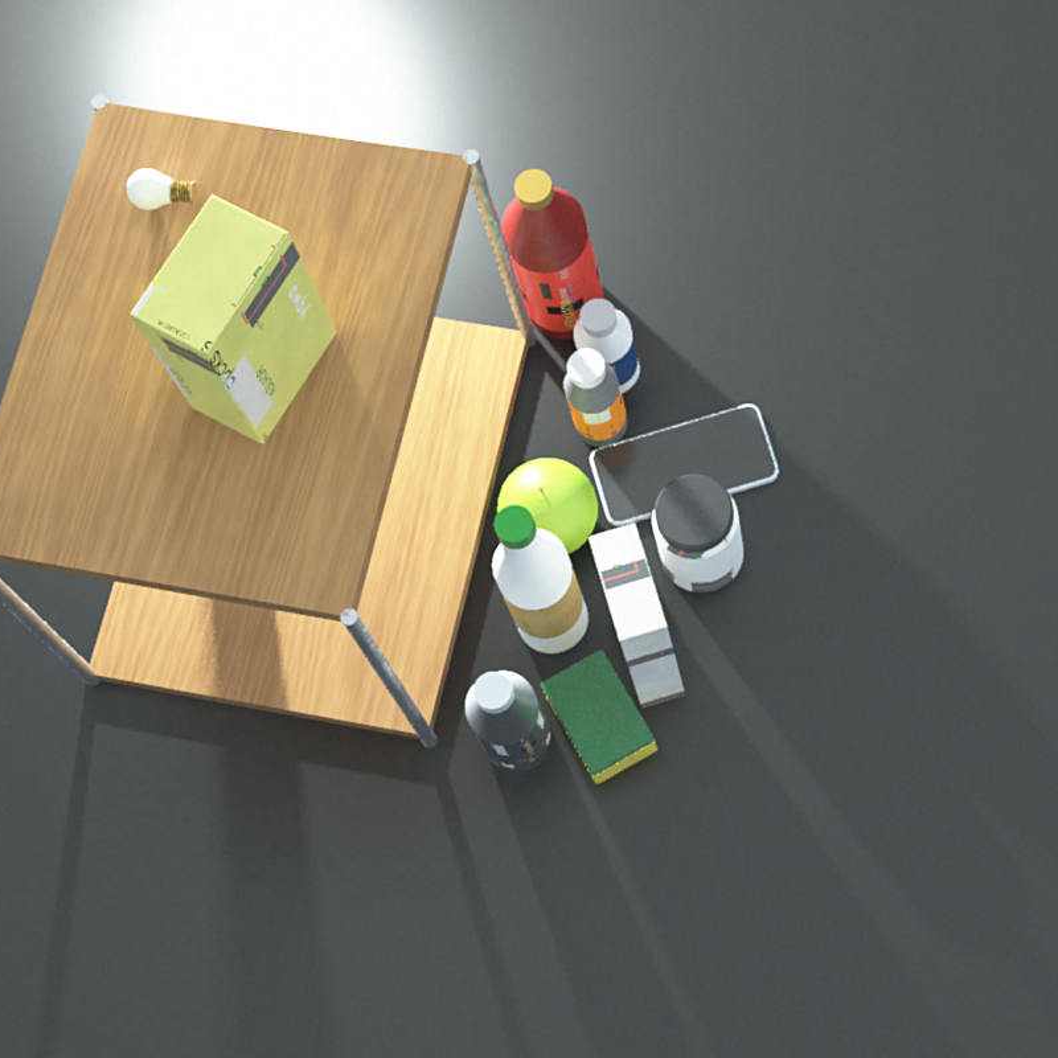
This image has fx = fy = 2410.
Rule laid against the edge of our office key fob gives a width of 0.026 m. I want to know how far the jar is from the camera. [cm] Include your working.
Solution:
Physical size ≈ 6.5 cm
Endpoints: (658, 539), (738, 526)
Size in the image = √((738 − 658)² + (539 − 526)²) = 81 px
Depth = focal length × physical size / size in the image = 2410 × 6.5 / 81 = 193.4 cm
